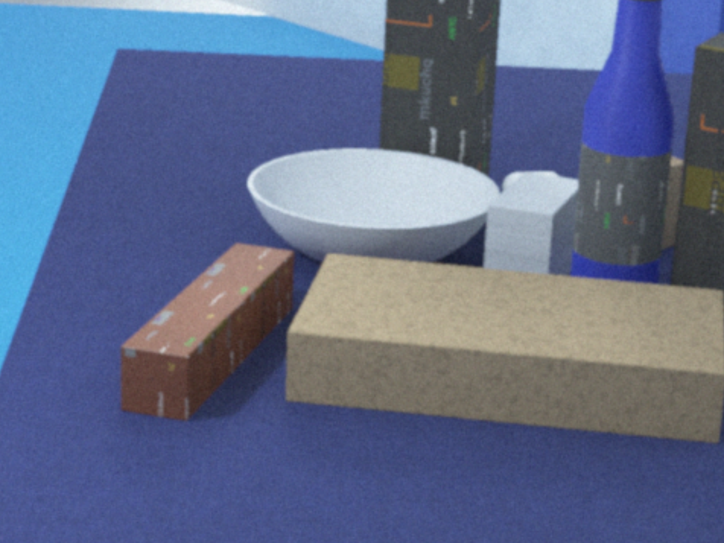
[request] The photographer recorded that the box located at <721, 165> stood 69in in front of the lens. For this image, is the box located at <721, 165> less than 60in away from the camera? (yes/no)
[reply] No
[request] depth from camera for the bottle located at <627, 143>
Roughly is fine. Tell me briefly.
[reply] The camera is 69in from the bottle located at <627, 143>.
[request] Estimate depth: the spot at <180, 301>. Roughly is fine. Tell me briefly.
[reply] The camera is 65in from the spot at <180, 301>.
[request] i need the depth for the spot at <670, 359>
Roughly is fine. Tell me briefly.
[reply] 61in from the camera.
